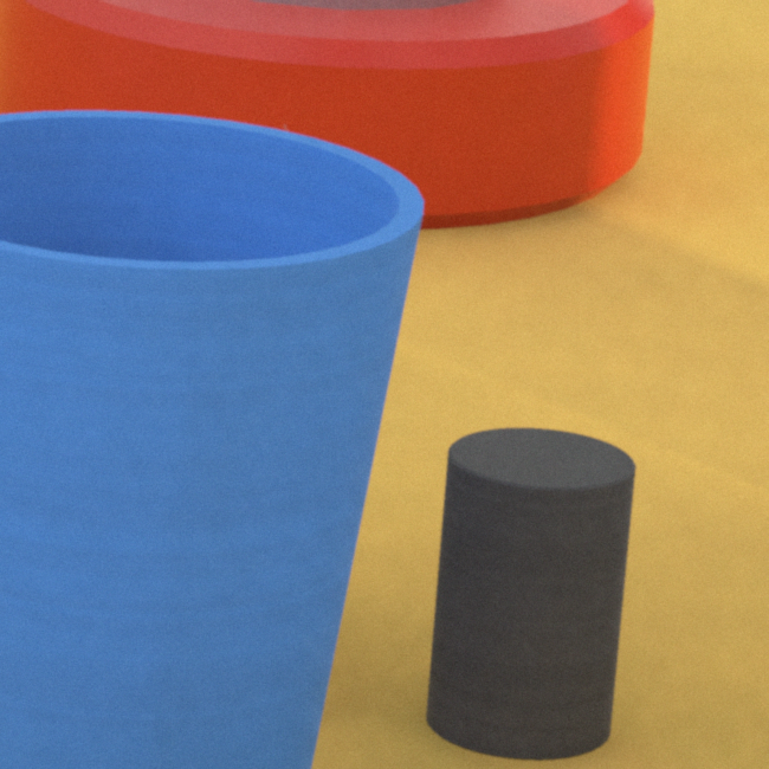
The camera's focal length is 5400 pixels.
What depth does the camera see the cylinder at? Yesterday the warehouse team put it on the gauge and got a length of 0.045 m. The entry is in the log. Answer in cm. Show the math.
True span ≈ 4.5 cm (given)
Opposite edges: (516, 759), (544, 429)
Span in pixels = √((544 − 516)² + (759 − 429)²) = 331 px
Distance = focal length × true span ÷ span in pixels = 5400 × 4.5 ÷ 331 = 73.4 cm
